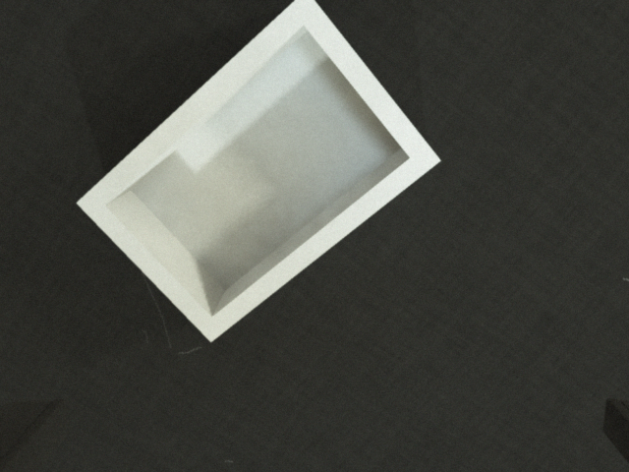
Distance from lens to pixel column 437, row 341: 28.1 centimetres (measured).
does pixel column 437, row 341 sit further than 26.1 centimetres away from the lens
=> yes
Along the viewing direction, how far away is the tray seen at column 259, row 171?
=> approximately 25.7 centimetres
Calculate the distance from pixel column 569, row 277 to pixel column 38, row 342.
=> approximately 26.4 centimetres
